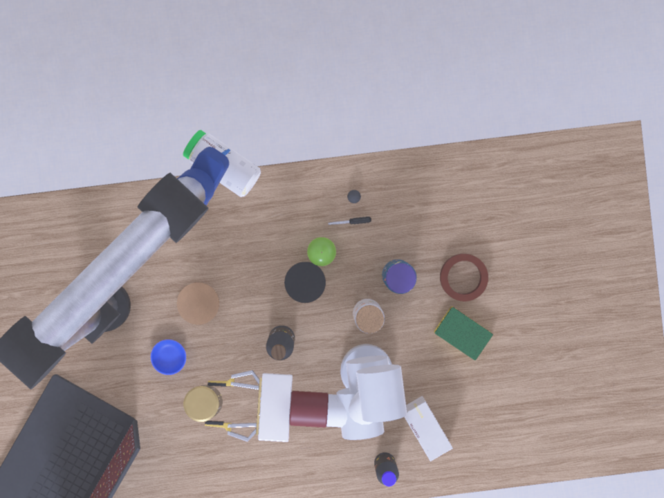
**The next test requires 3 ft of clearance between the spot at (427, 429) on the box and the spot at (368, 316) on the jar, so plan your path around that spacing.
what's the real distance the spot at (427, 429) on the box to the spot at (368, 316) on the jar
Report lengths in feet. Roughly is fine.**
I get 1 ft.

